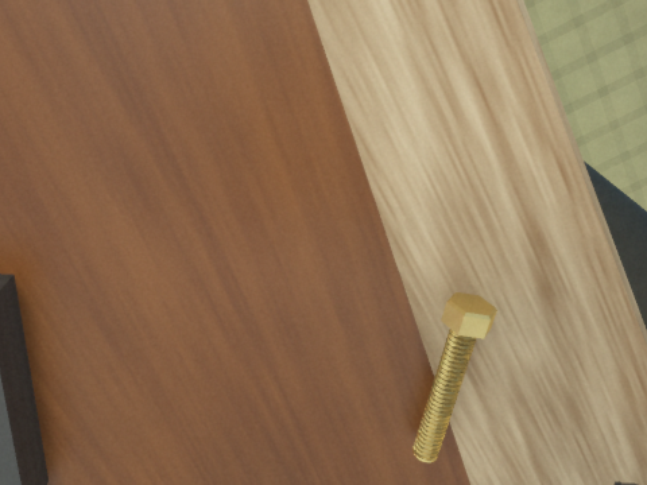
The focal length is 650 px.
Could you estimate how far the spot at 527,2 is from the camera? 862 millimeters.
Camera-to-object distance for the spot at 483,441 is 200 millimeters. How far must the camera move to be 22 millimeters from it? 178 millimeters.
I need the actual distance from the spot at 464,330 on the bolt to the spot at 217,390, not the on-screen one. 73 millimeters.
